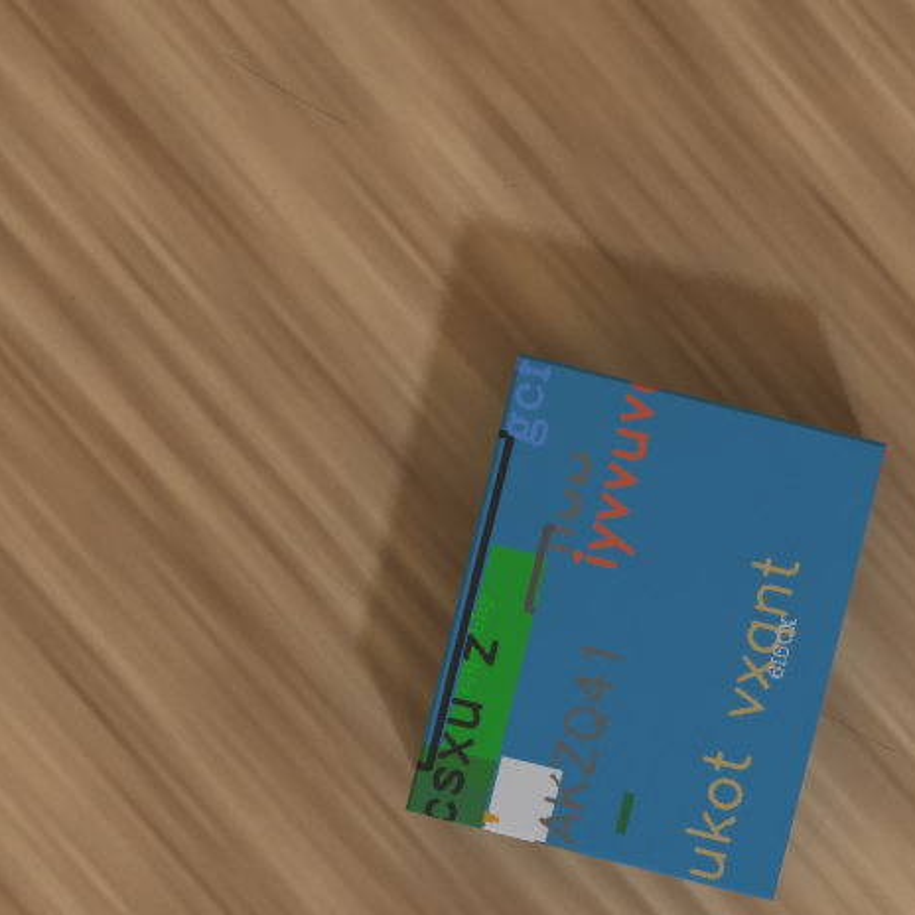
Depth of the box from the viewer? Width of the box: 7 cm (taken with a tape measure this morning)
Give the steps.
Actual size ~ 7.0 cm (as stated)
Edge pixels: (461, 581), (829, 672)
Size in the image = sqrt((829 - 461)**2 + (672 - 581)**2) = 379 px
Focal length ~ 1690 px
Distance from the camera = focal length * actual size / size in the image = 1690 * 7.0 / 379 = 31.2 cm
